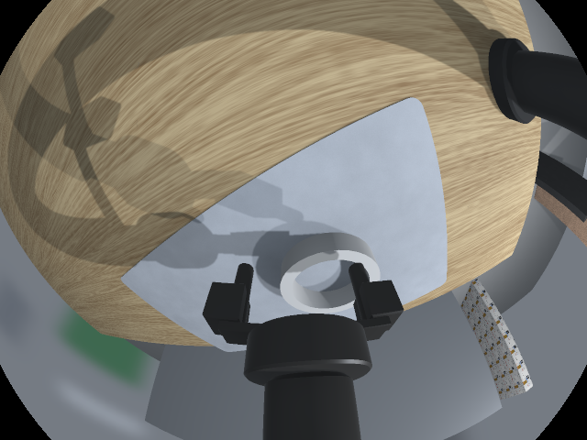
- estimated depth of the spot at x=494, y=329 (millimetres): 1048
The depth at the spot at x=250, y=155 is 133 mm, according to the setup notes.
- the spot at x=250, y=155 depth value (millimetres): 133
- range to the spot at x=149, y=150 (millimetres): 126
